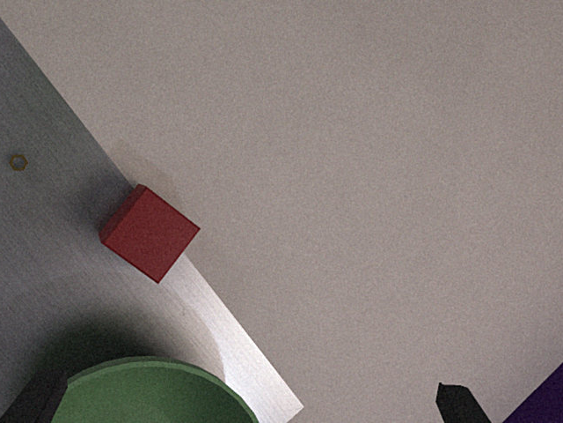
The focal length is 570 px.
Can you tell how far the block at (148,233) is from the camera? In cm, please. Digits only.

33

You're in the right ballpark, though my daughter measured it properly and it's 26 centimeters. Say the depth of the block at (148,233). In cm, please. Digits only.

26

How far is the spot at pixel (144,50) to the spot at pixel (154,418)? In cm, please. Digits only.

19

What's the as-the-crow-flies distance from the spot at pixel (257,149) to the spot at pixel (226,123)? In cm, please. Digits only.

2

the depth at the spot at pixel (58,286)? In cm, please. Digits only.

28

